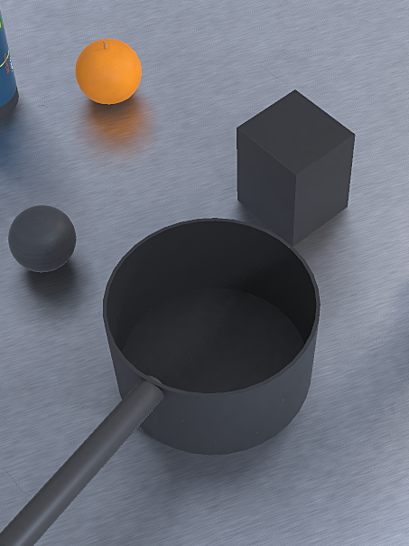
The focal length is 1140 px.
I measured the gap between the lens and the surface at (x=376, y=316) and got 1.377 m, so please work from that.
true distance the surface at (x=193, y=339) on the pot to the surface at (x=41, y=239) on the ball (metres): 0.218
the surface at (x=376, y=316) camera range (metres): 1.377
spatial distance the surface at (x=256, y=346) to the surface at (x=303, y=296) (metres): 0.094
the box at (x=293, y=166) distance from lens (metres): 1.341
